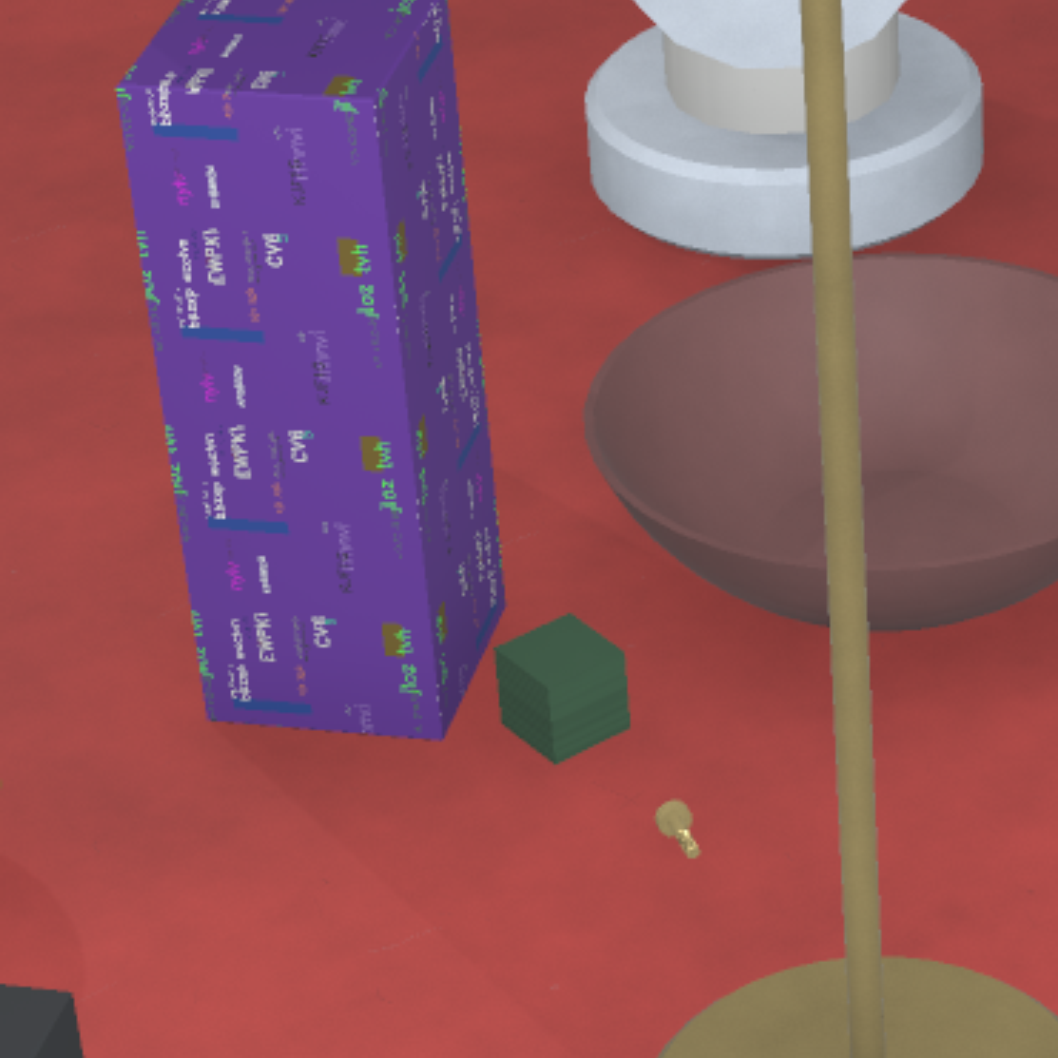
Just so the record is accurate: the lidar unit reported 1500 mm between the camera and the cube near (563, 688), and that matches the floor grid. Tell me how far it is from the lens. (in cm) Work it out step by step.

Depth ≈ 150.0 cm (from the question)
There's nothing to calculate: the depth is 150.0 cm.
